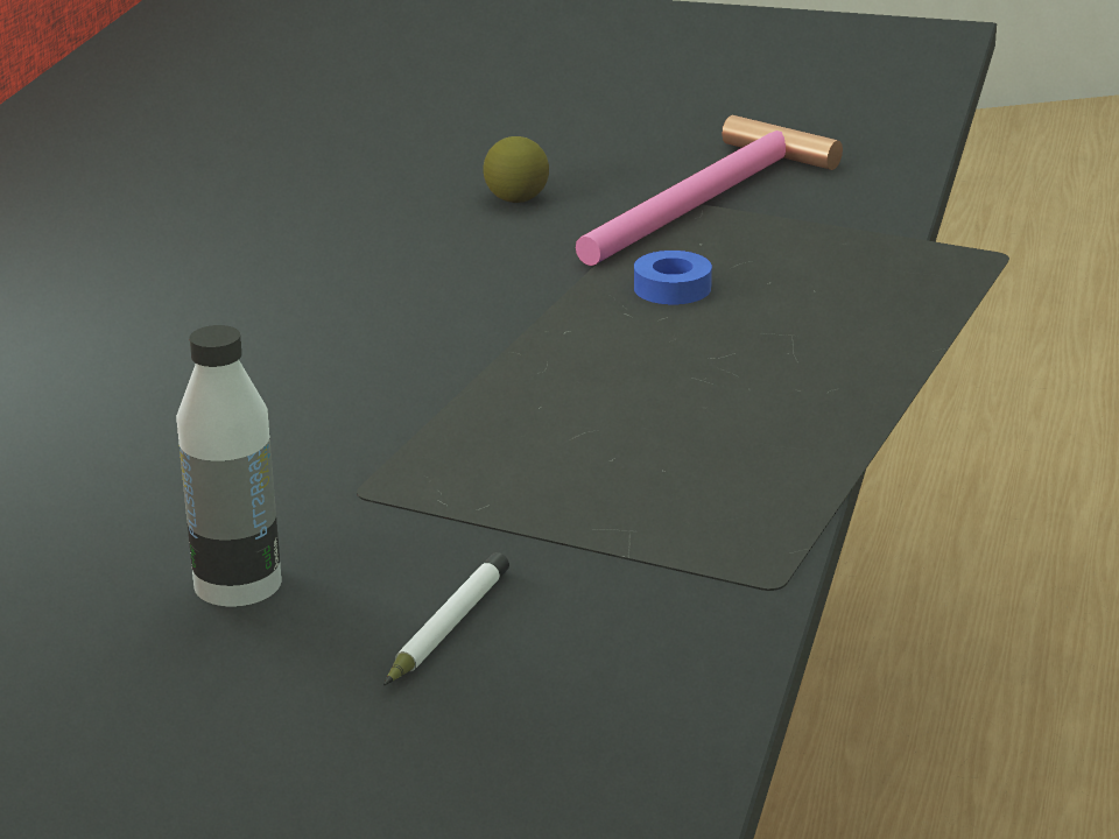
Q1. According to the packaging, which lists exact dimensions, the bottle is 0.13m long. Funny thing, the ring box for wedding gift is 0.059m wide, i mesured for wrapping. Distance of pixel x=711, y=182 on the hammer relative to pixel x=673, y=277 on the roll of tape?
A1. approximately 0.14m

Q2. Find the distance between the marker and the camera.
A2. approximately 1.01m

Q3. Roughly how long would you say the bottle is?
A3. 0.13m

